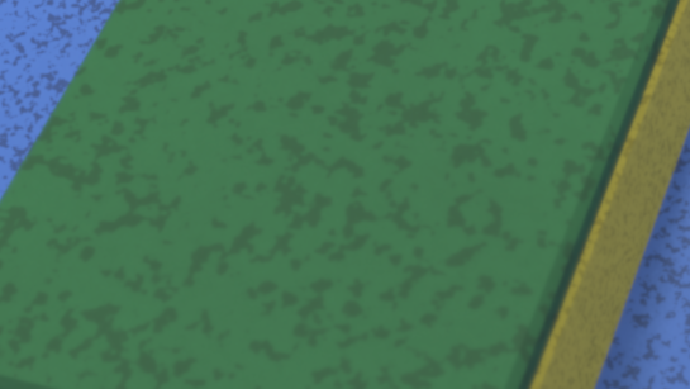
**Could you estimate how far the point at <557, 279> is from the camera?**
212 mm

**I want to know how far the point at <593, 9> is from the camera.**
233 mm

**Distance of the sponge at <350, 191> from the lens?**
222 mm

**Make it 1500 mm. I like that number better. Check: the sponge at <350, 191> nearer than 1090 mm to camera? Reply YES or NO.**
YES

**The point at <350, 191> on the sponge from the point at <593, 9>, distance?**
35 mm

